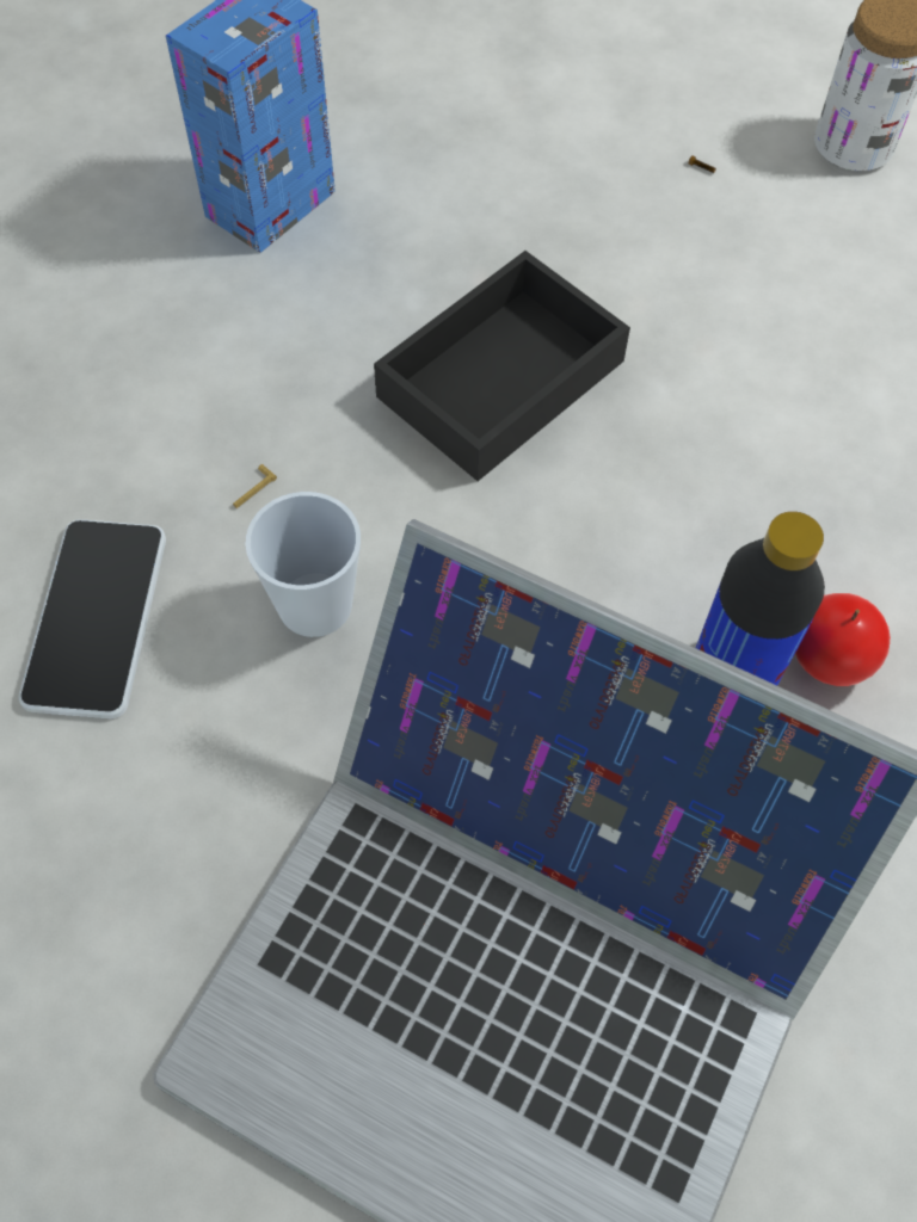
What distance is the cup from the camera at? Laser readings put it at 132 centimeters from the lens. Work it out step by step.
Distance ≈ 132.0 cm, as given
No estimate is needed, so the answer is 132.0 cm.
